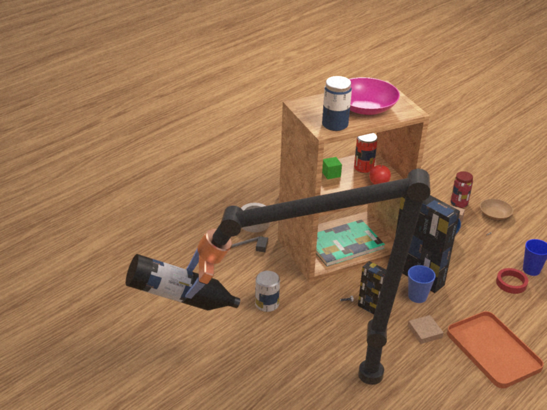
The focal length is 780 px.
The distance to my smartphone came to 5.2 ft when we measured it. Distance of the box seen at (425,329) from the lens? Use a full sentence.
The box seen at (425,329) sits 7.6 ft from the camera.

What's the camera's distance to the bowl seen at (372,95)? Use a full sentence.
The depth of the bowl seen at (372,95) is 7.9 ft.

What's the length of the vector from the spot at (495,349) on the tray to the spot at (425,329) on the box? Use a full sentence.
A straight line from the spot at (495,349) on the tray to the spot at (425,329) on the box would be 0.7 ft long.

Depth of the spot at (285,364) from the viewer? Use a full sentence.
The spot at (285,364) has a depth from the camera of 7.3 ft.

